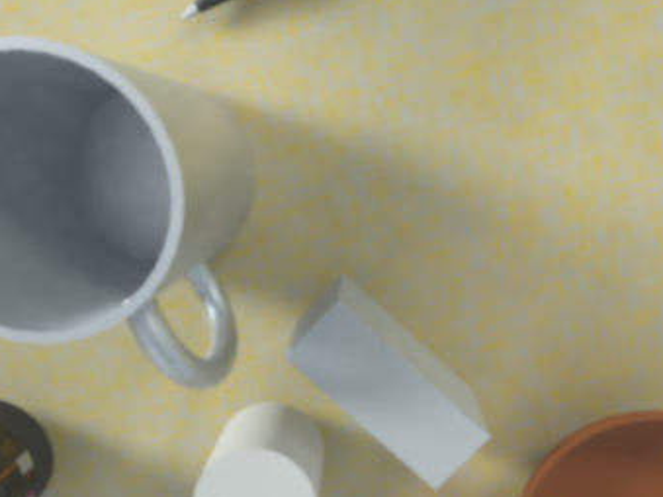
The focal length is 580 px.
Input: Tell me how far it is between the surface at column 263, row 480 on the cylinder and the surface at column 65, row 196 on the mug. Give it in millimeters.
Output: That's roughly 135 millimetres.
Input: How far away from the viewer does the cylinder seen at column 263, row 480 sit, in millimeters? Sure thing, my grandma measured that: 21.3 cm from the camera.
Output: Depth: 213 millimetres.
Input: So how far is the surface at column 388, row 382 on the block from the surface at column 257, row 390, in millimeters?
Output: It comes to 70 millimetres.
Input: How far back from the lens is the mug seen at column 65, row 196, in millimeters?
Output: 227 millimetres.
